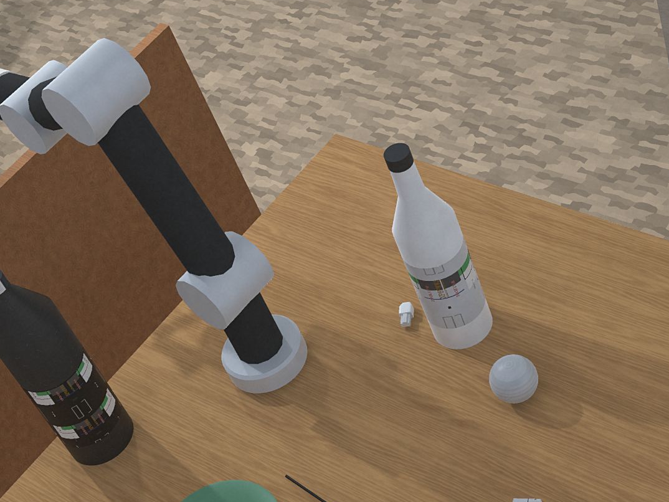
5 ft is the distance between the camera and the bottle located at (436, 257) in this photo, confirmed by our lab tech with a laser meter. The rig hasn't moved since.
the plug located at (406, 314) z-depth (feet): 5.5
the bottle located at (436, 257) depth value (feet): 5
